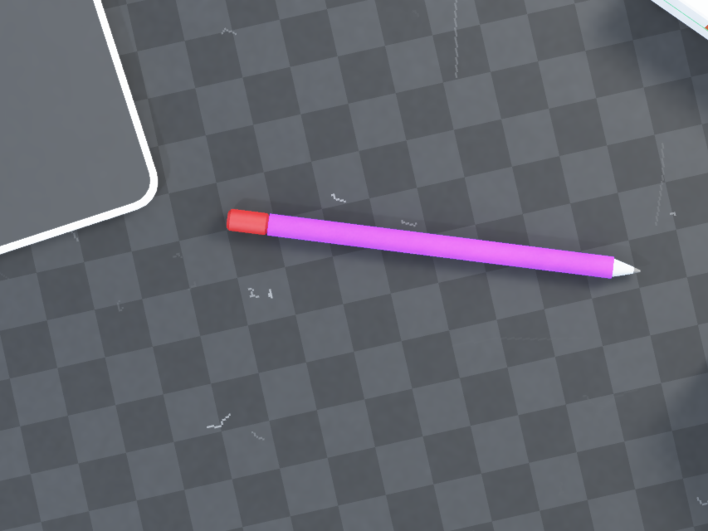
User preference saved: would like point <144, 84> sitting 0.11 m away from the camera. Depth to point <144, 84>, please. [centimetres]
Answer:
about 79.3 cm
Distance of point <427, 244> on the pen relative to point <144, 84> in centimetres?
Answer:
about 11.6 cm
